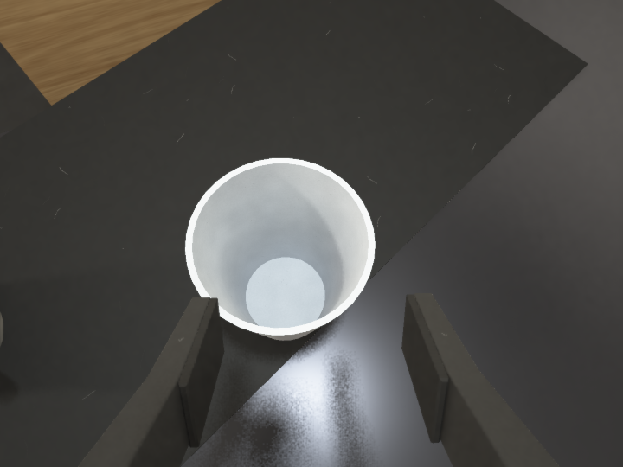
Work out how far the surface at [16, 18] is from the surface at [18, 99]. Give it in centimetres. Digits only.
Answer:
92.7
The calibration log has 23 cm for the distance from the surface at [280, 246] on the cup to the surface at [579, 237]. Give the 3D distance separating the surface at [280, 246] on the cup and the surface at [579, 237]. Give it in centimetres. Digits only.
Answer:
23
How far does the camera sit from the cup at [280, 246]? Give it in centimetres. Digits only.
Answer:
29.3
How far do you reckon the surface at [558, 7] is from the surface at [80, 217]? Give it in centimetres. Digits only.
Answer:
47.7
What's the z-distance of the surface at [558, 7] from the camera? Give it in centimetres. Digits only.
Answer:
42.1
